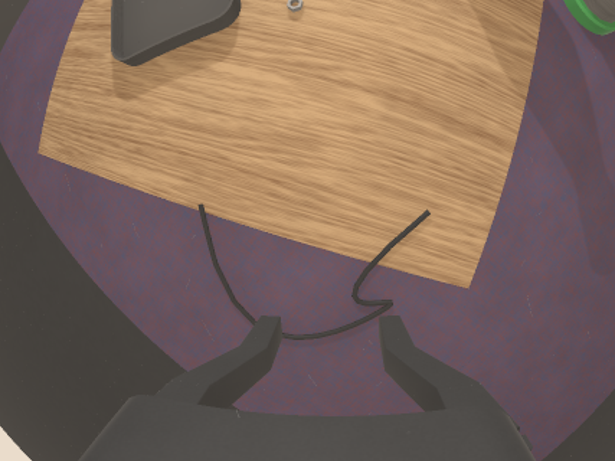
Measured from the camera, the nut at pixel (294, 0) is 24.2 cm away.
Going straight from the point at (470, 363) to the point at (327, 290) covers 17.2 cm.
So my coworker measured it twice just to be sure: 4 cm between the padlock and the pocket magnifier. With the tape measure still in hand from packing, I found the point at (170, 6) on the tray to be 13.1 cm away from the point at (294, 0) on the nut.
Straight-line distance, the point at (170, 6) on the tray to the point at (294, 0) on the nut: 13.1 cm.
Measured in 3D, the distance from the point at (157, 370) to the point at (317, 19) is 169.6 cm.
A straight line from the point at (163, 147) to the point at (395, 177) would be 21.7 cm long.
